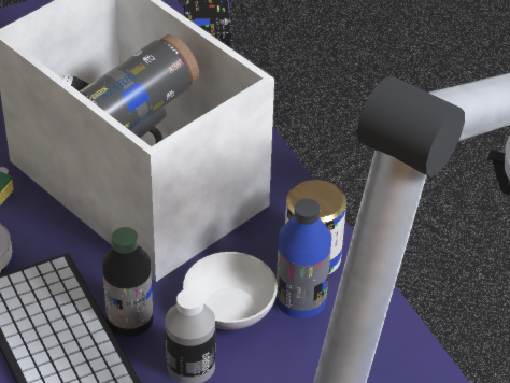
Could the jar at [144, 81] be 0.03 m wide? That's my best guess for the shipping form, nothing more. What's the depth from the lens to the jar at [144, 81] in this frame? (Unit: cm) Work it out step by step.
Actual span ≈ 7.2 cm
Edge pixels: (126, 59), (160, 107)
Span in the image = √((160 − 126)² + (107 − 59)²) = 59 px
Focal length ≈ 1440 px
Depth = focal length × actual span ÷ span in the image = 1440 × 7.2 ÷ 59 = 175.7 cm
